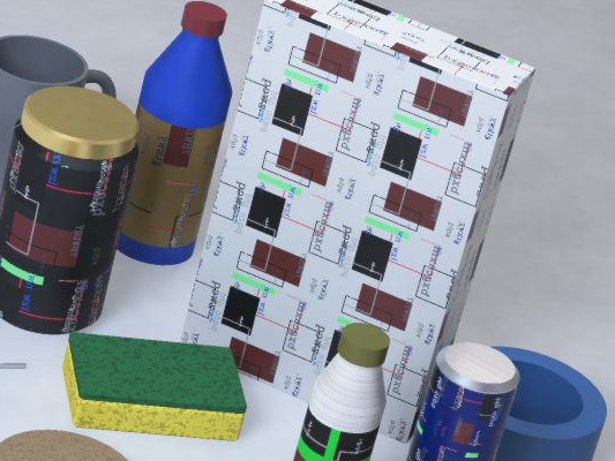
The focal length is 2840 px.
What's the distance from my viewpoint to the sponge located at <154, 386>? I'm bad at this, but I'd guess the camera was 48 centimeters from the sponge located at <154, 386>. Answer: 183 centimeters
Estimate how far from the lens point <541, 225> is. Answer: 221 centimeters
